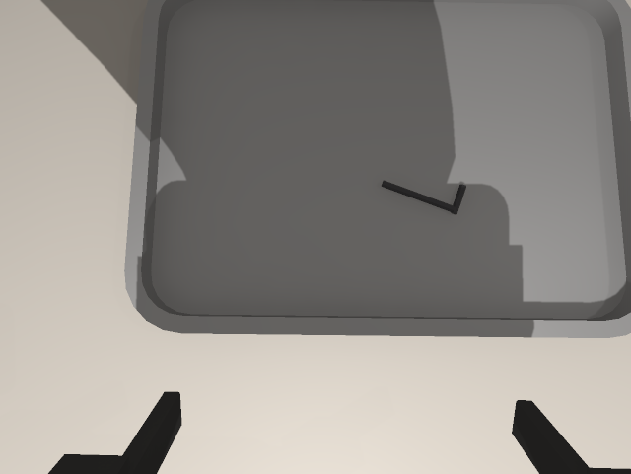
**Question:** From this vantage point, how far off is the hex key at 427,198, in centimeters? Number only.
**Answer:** 17.5

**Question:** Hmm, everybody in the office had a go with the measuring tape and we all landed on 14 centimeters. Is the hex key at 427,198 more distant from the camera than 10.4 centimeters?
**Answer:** Yes

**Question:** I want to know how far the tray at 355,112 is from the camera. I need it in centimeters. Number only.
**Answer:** 14.6

